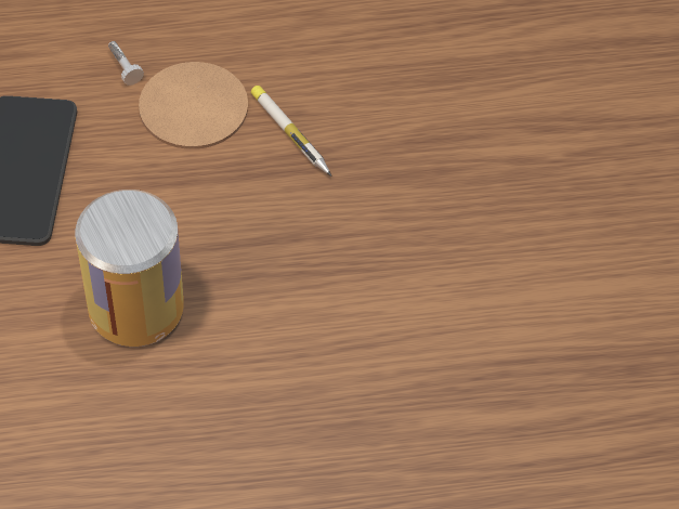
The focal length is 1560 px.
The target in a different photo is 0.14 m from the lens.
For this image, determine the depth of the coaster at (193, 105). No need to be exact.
Approx. 1.32 m
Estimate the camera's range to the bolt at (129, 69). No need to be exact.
Approx. 1.32 m
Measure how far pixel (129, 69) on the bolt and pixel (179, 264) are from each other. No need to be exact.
Approx. 0.24 m
